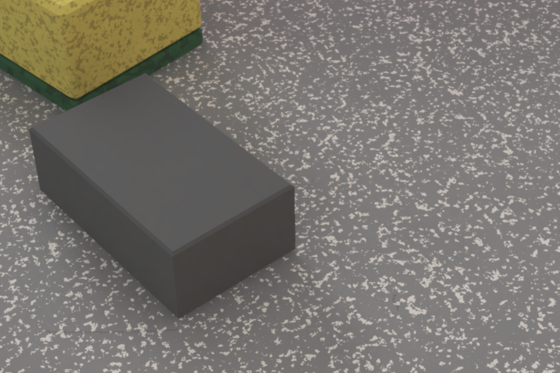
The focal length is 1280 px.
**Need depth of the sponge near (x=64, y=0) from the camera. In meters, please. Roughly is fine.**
0.38 m

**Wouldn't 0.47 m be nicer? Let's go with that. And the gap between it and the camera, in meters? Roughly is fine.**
0.38 m

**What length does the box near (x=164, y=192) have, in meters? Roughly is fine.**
0.07 m

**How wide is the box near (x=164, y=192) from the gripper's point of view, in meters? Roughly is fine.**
0.05 m

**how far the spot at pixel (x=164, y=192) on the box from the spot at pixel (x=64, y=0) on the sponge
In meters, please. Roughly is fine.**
0.08 m

